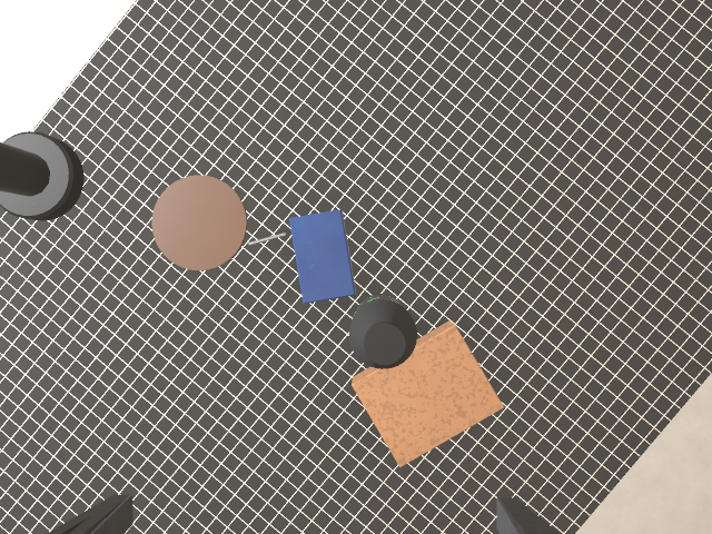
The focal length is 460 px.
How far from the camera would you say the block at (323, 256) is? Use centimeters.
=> roughly 45.1 centimetres
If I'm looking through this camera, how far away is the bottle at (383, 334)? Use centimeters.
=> roughly 32.9 centimetres
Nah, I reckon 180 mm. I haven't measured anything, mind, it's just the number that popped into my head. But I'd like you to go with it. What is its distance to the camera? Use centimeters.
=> roughly 32.9 centimetres
